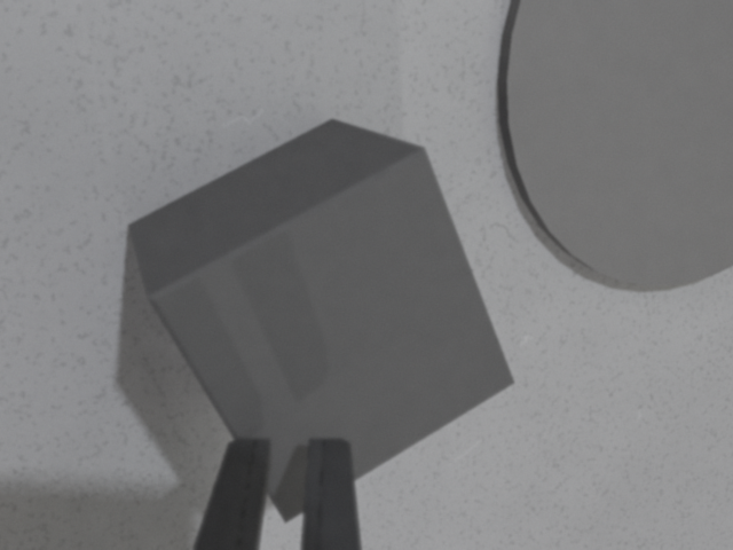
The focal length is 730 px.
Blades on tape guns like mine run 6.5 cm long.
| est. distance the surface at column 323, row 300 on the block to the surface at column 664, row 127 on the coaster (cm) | 10 |
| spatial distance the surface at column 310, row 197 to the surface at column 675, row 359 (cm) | 13 |
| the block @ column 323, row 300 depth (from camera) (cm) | 11 |
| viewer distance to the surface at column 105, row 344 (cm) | 14 |
